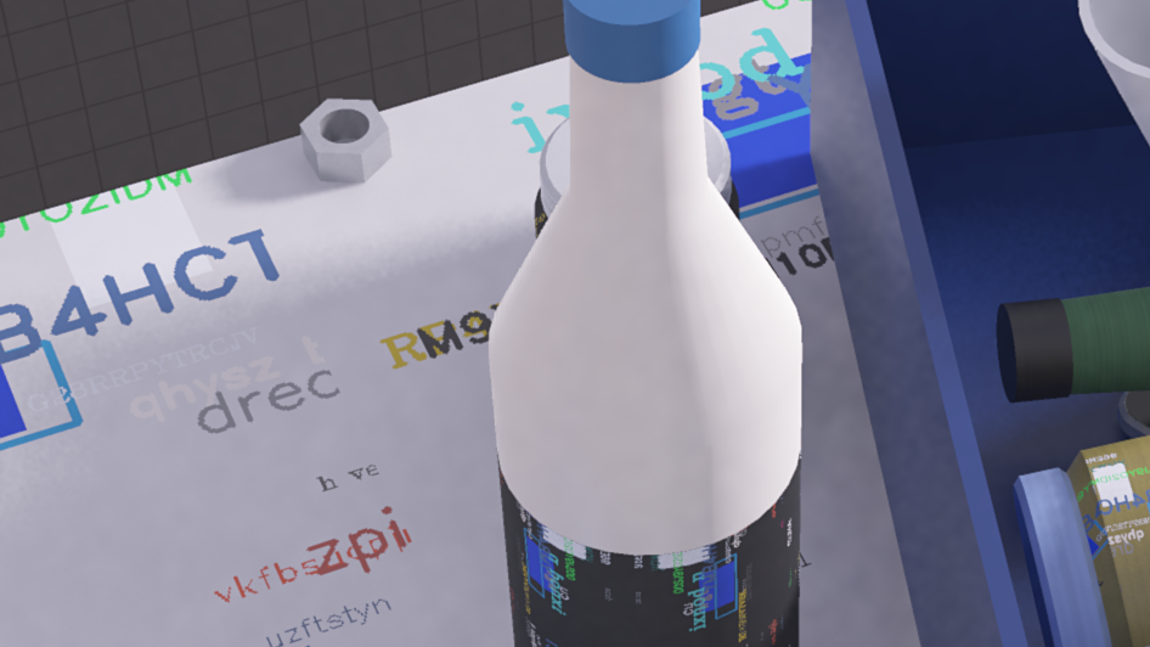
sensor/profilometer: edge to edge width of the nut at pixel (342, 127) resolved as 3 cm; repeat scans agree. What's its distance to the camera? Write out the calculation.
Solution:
Actual span ≈ 3.0 cm (as stated)
Opposite edges: (302, 140), (389, 140)
Span in the image = 389 - 302 = 87 px
Focal length ≈ 3420 px
Distance = focal length * actual span / span in the image = 3420 * 3.0 / 87 = 117.9 cm
